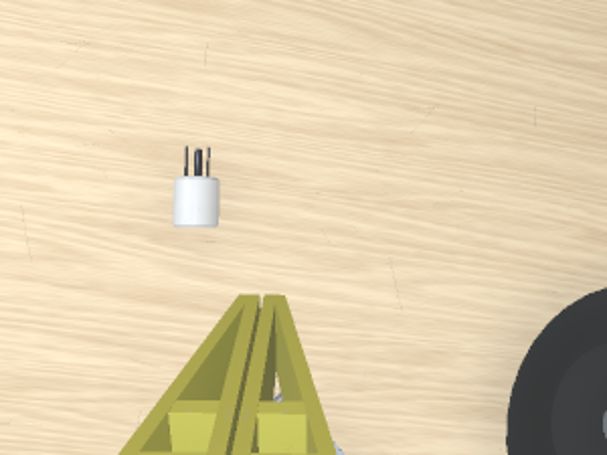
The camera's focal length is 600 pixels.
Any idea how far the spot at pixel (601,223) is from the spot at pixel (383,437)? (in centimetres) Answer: 20.7
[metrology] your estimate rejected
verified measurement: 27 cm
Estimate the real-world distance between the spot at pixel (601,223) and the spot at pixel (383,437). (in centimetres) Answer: 27
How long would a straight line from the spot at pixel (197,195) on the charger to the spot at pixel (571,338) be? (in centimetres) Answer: 33.6
